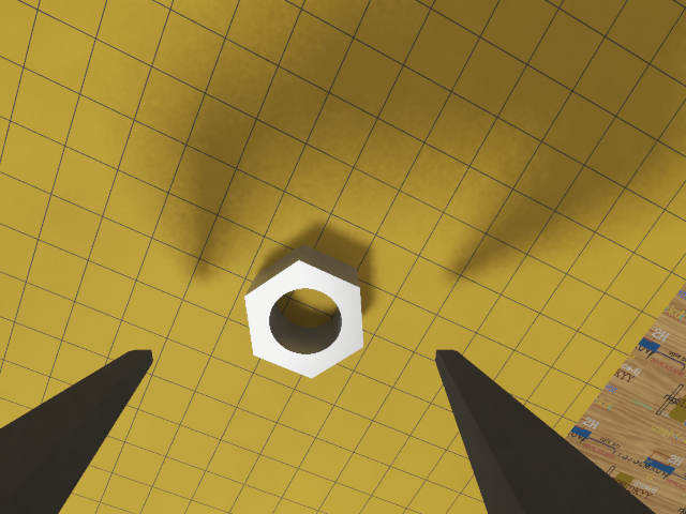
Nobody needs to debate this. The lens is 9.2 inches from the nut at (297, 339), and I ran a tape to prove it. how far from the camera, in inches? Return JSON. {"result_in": 9.2}
